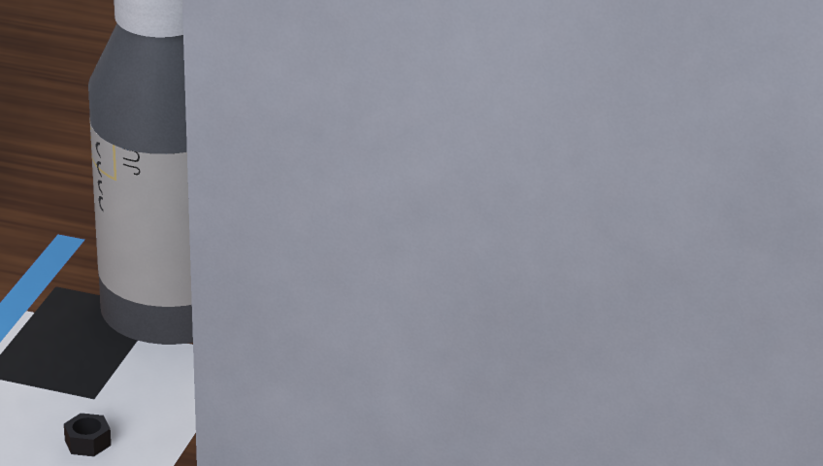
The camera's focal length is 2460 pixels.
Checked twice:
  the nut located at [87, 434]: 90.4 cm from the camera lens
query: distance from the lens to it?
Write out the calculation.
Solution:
Distance from the camera = 90.4 cm, as given
There's nothing to calculate: the depth is 90.4 cm.
